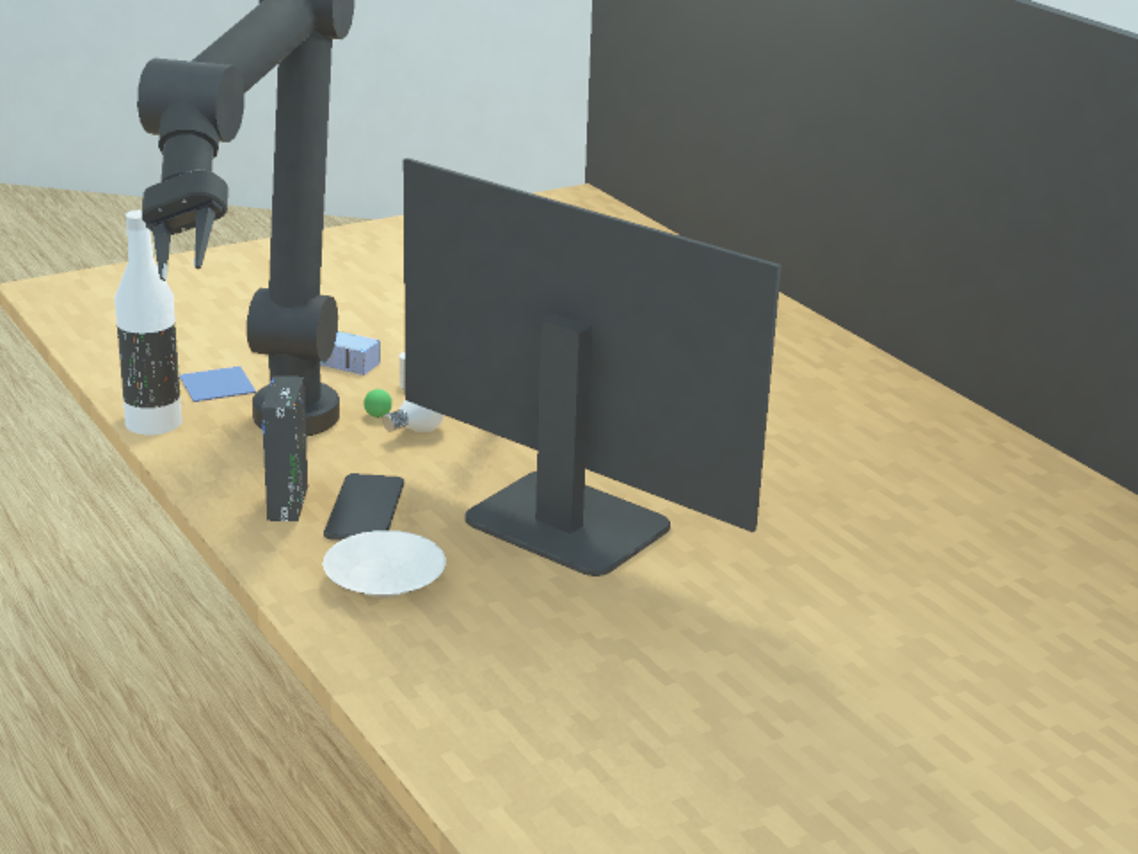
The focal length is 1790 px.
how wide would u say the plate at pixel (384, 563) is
14 cm

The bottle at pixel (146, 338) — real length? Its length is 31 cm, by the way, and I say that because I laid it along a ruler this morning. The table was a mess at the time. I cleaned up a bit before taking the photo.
31 cm

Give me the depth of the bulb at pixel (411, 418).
243 cm

